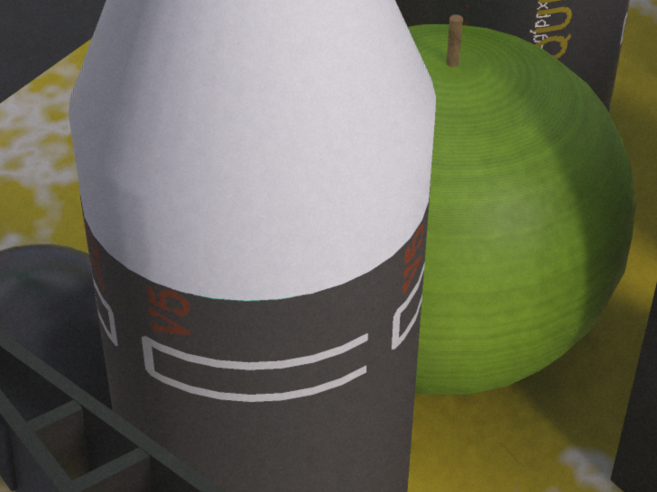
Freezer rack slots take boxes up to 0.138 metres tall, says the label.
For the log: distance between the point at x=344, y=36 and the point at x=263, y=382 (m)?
0.053 metres
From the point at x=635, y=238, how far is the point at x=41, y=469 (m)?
0.226 metres
